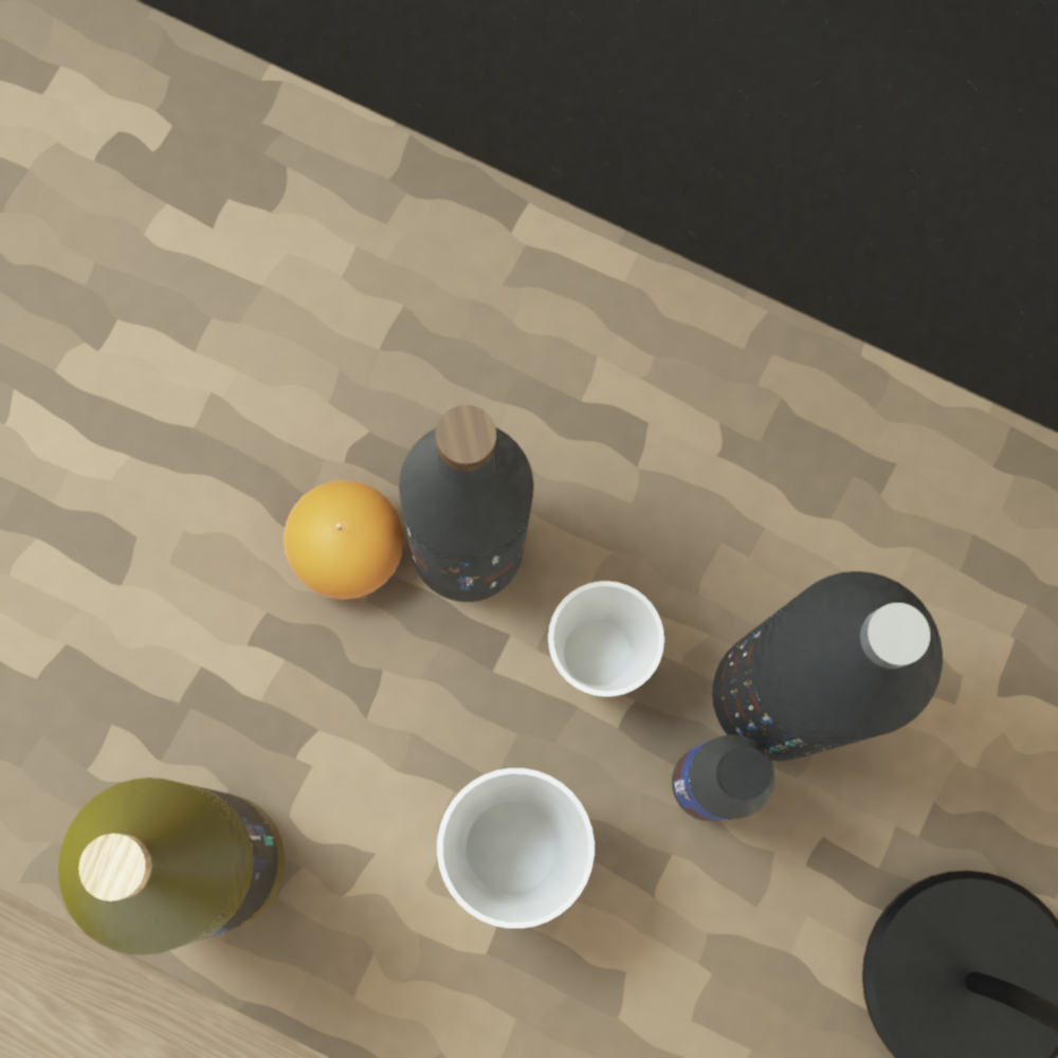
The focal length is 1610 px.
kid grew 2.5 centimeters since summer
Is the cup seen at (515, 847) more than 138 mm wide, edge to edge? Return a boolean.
false
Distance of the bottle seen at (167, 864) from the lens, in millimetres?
770
